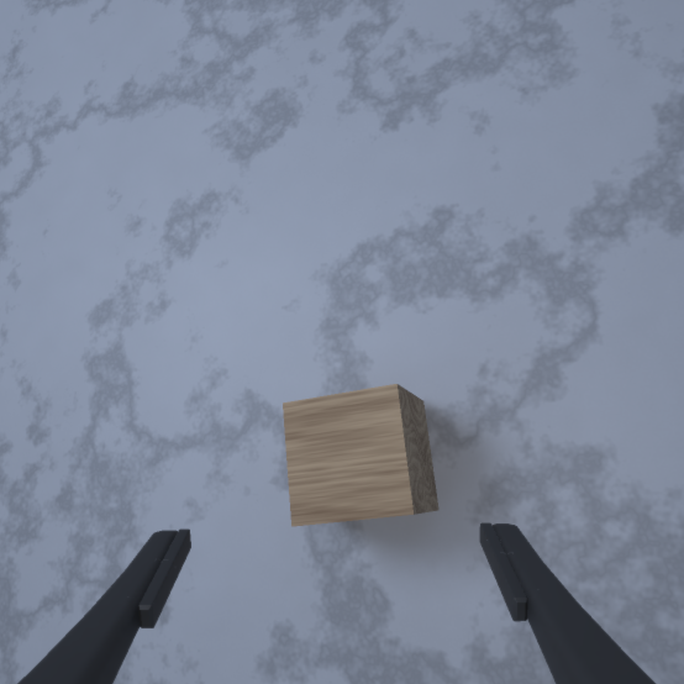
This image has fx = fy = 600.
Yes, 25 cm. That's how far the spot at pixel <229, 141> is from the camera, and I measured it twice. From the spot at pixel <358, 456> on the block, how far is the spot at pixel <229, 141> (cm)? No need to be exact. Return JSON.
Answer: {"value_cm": 15}
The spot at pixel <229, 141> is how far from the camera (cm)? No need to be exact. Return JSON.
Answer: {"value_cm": 25}
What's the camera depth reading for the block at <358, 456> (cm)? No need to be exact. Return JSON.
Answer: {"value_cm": 16}
